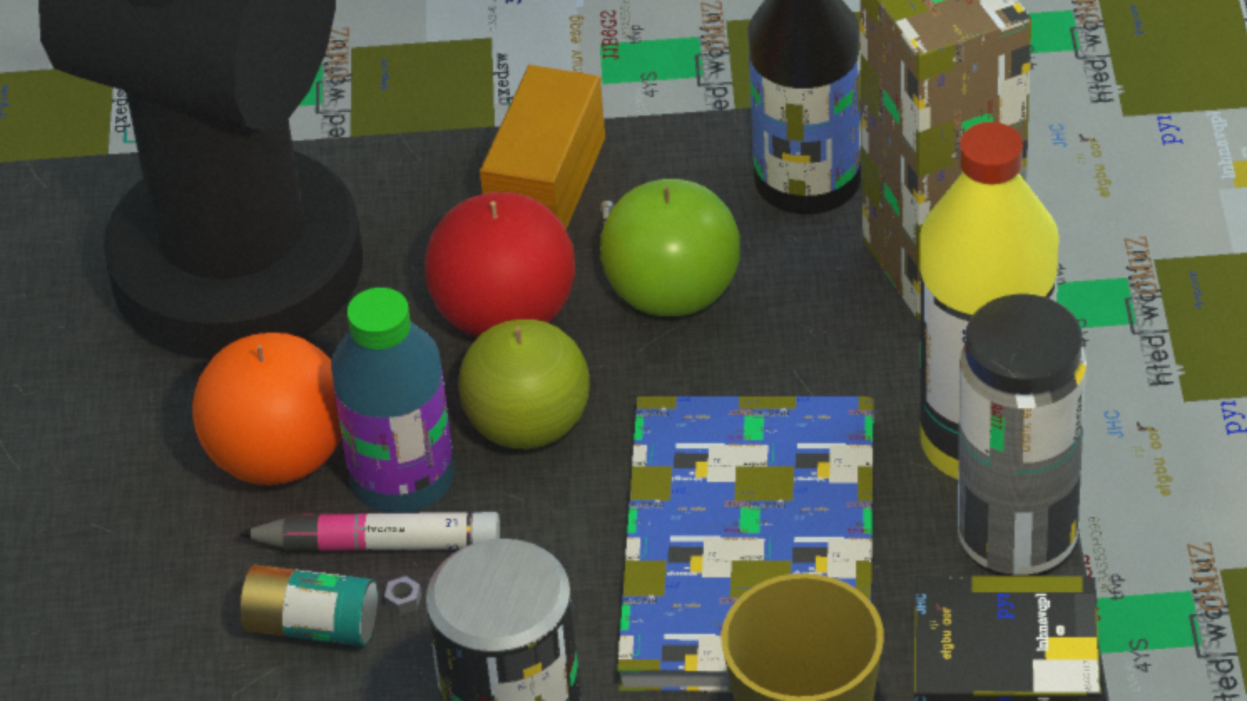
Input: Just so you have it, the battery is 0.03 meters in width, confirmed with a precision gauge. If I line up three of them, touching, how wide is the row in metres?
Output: Going by the figure you gave, it's 0.09 meters.
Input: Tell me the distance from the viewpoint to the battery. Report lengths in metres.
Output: The camera is 1.66 meters from the battery.
